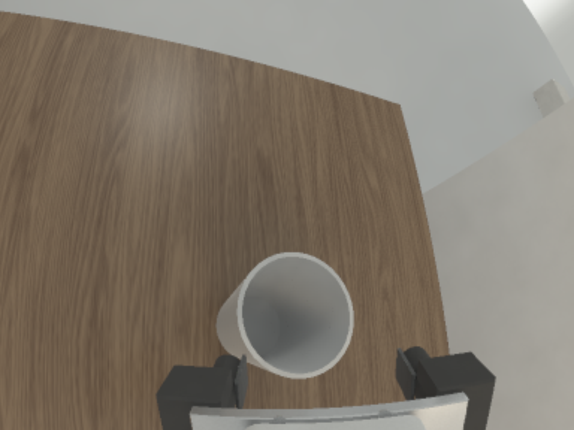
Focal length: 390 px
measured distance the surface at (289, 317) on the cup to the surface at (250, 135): 17.5 cm
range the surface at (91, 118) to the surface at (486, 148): 210.3 cm
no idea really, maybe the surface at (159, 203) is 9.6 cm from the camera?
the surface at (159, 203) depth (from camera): 30.2 cm
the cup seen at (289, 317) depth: 29.8 cm
